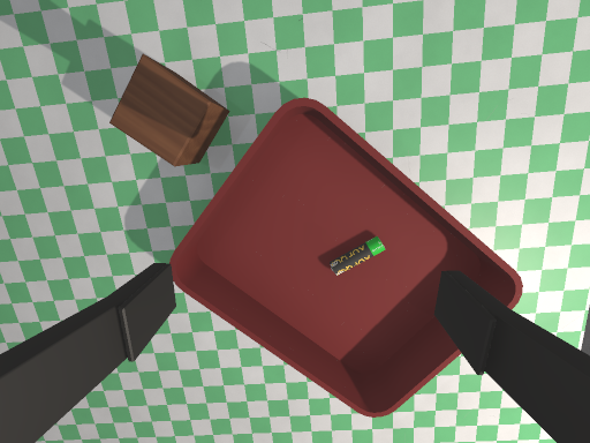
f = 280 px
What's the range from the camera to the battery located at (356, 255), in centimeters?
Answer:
Roughly 25.3 centimeters.
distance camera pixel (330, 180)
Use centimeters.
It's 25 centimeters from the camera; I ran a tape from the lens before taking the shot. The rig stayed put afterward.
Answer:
25 centimeters from the camera.
